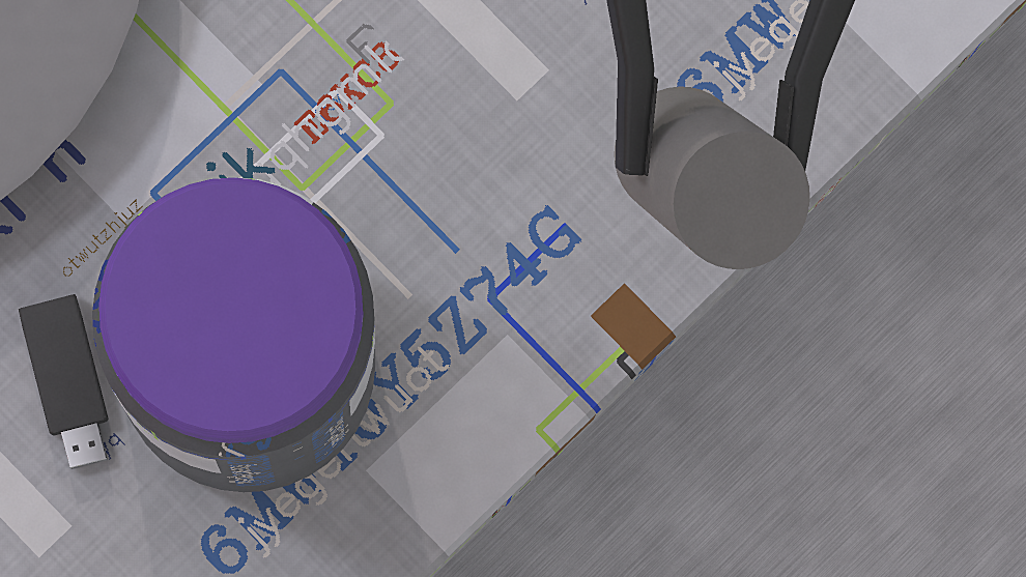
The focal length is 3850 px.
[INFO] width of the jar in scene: 8 cm
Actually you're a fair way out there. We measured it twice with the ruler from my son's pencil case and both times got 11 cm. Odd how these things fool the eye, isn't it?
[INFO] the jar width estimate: 11 cm
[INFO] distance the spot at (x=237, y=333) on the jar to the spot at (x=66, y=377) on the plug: 19 cm
